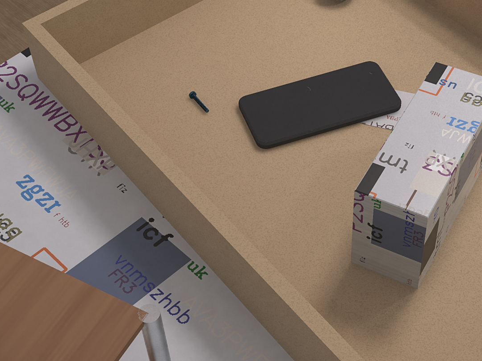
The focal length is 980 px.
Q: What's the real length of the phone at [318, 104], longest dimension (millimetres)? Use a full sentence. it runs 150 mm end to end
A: The true length of the phone at [318, 104], not its pixel size, is 150 mm.
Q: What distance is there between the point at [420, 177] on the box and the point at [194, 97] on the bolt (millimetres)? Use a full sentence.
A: In the real scene, the point at [420, 177] on the box and the point at [194, 97] on the bolt are separated by 291 mm, point to point.
